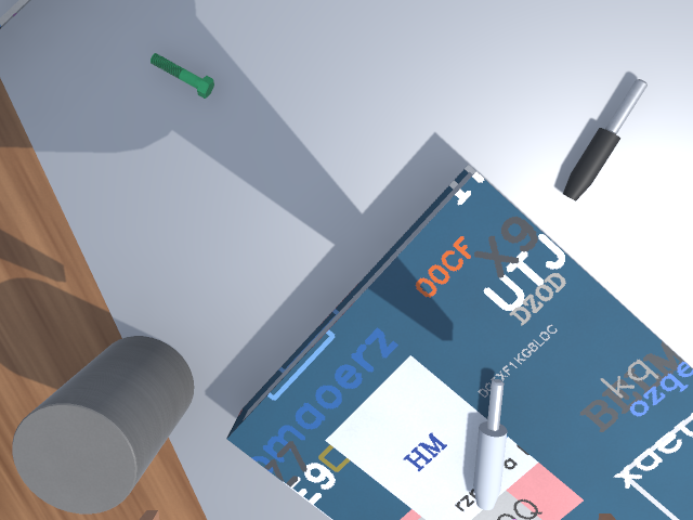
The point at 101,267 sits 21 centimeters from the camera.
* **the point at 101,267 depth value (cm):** 21
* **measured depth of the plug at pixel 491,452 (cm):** 18
